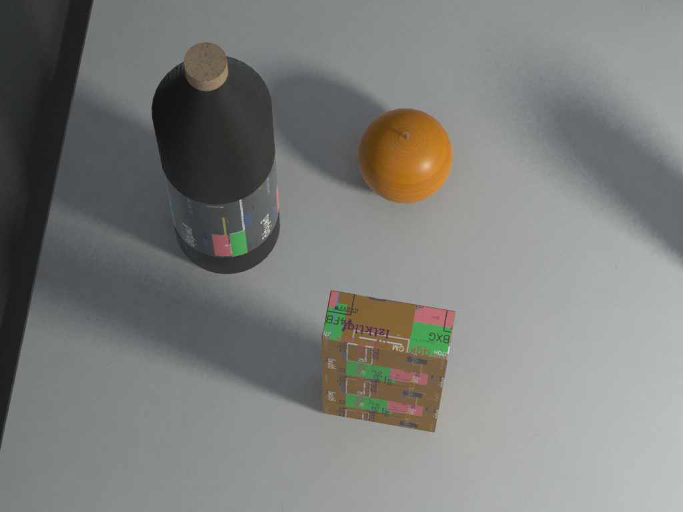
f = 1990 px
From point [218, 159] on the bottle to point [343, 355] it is 0.17 m.
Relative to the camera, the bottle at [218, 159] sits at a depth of 1.44 m.
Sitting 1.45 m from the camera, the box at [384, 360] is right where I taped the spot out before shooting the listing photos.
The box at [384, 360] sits 1.45 m from the camera.
